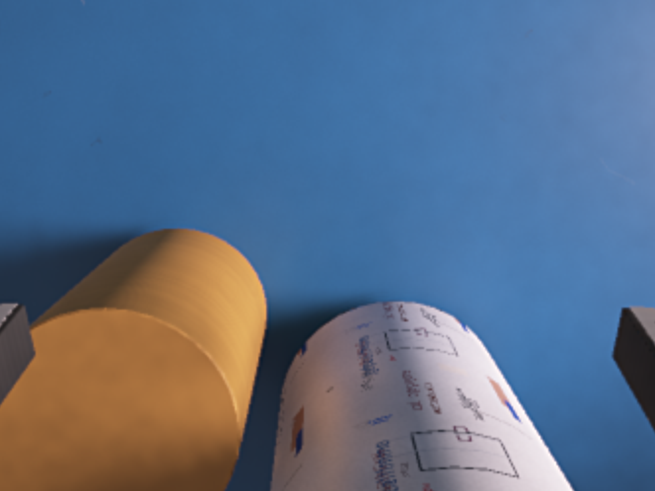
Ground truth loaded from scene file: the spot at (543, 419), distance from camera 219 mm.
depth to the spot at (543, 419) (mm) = 219
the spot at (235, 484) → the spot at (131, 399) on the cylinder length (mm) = 97
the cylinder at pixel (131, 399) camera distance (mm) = 139
